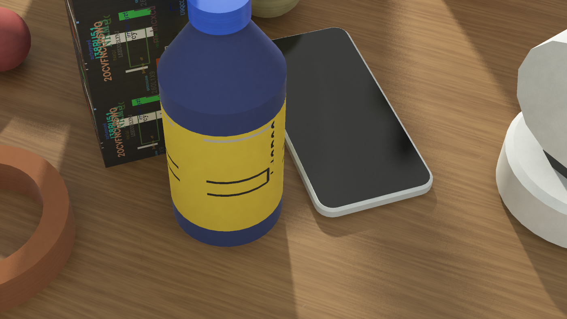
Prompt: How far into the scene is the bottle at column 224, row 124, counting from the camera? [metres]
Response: 0.421

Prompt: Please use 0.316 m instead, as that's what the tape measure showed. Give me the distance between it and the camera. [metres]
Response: 0.316

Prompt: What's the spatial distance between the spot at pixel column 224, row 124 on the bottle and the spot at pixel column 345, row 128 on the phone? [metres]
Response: 0.11

